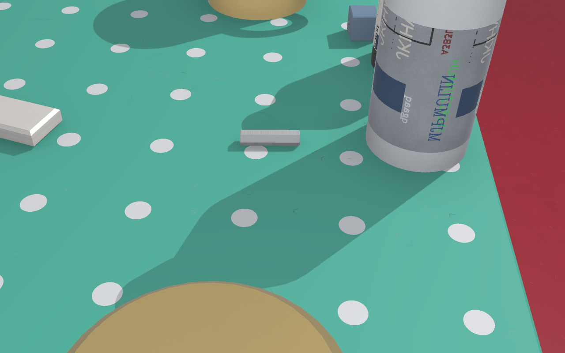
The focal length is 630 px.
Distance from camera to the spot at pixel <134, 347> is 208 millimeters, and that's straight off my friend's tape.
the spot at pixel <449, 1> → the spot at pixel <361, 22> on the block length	254 millimeters.
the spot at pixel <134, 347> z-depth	208 millimeters.
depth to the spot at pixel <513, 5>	3663 millimeters.
